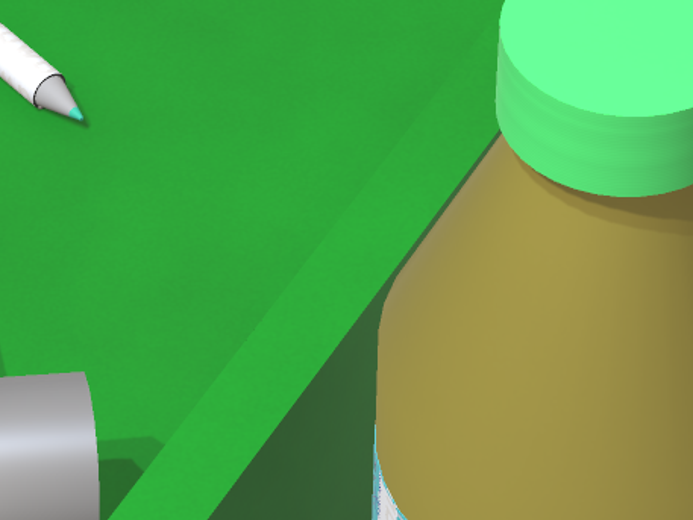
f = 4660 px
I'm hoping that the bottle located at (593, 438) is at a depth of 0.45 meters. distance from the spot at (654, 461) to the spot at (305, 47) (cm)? Roughly 24.7 cm
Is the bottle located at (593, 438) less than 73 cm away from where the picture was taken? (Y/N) Y
